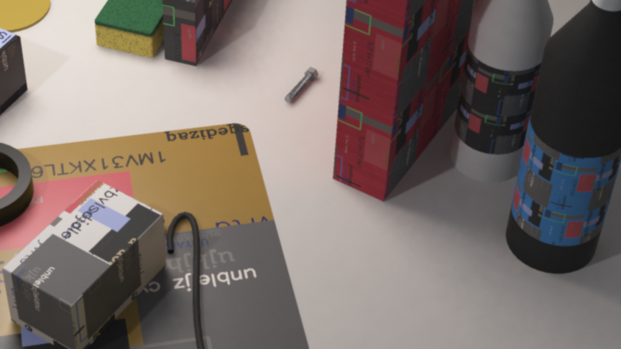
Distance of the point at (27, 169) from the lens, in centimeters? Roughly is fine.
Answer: 132
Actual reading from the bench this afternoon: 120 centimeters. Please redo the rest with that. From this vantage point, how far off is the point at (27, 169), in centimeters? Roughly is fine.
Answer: 120
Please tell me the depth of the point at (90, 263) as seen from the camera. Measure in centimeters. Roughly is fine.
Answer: 107
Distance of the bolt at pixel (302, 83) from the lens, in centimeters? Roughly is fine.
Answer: 132
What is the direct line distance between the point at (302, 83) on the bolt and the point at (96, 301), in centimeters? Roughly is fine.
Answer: 35
